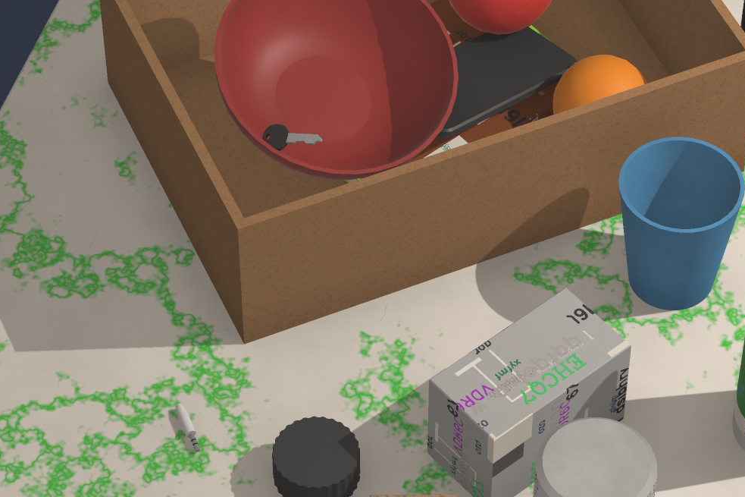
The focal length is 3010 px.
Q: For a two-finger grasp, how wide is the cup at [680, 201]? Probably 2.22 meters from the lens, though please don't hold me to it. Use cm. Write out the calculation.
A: Distance from the camera ≈ 197.8 cm
Opposite edges: (624, 228), (736, 217)
Apparent span = √((736 - 624)² + (228 - 217)²) = 113 px
True span = distance from the camera · apparent span / focal length = 197.8 · 113 / 3010 = 7.4 cm
